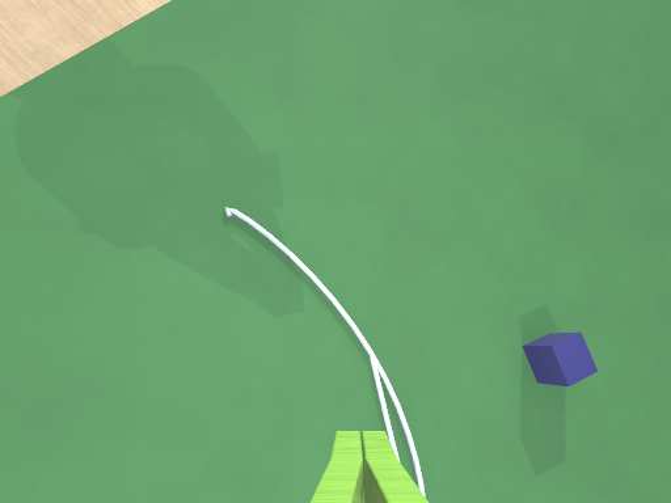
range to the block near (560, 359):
0.261 m
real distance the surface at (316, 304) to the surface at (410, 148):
0.147 m
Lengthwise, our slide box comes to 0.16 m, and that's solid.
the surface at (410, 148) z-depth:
0.306 m
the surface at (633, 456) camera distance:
0.291 m
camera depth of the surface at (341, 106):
0.299 m
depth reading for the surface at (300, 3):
0.312 m
